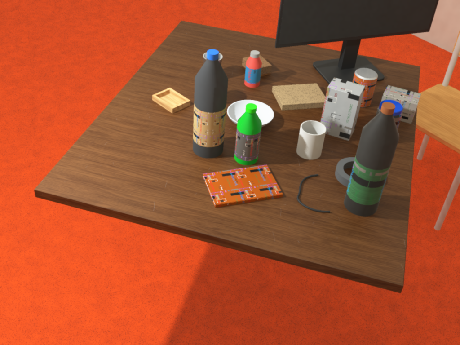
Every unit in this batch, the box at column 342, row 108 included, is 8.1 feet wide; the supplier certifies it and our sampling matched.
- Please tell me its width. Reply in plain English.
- Roughly 0.3 feet. The 8.1 feet figure must have the wrong number or unit.
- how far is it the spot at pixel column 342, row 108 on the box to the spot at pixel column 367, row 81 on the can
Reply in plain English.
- About 0.7 feet, straight-line.
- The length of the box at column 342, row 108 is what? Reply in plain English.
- Around 0.6 feet long.
